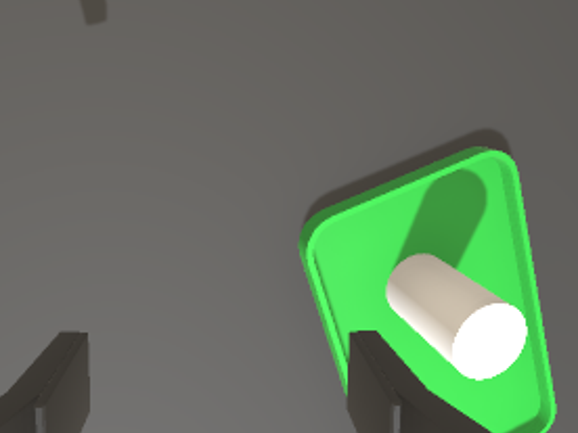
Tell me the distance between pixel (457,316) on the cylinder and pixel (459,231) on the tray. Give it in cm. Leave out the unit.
7.1

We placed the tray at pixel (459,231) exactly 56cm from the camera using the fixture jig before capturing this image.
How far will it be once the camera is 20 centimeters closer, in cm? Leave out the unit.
36

